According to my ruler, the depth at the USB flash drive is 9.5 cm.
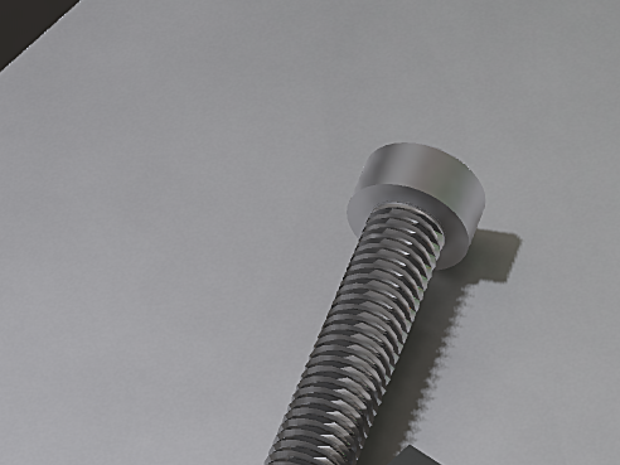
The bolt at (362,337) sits 75 cm from the camera.
